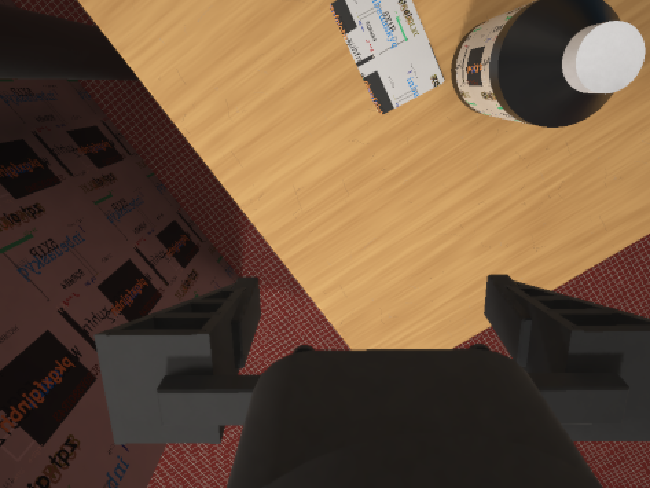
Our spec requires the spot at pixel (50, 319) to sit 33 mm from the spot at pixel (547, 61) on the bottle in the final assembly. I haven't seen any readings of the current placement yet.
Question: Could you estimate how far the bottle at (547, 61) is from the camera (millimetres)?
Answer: 229 mm

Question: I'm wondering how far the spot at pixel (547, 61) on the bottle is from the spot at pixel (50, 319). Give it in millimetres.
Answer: 630 mm

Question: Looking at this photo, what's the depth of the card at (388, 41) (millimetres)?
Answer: 345 mm

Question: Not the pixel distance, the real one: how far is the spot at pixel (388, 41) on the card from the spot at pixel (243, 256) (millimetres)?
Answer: 905 mm

